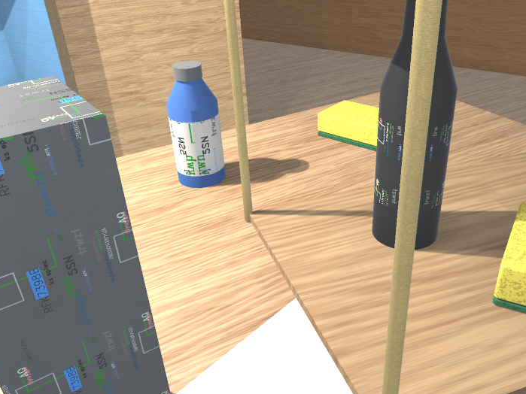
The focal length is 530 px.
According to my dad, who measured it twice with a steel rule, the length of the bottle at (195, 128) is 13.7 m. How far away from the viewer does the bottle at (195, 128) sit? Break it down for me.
13.7 m can't be right, so I'll go by the picture.
True size ≈ 13.7 cm
Edges: (185, 61), (203, 187)
Size in the image = √((203 − 185)² + (187 − 61)²) = 127 px
Distance from the camera = focal length × true size / size in the image = 530 × 13.7 / 127 = 57.2 cm
